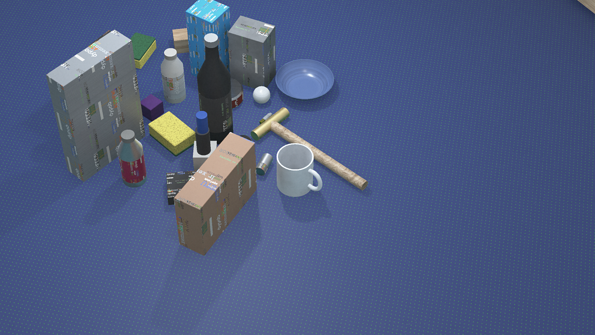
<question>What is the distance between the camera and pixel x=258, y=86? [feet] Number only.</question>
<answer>8.4</answer>
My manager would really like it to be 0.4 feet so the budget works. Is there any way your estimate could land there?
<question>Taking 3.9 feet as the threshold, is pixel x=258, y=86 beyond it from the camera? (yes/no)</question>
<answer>yes</answer>
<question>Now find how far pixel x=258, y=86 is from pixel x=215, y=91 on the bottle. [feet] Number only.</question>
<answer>0.7</answer>
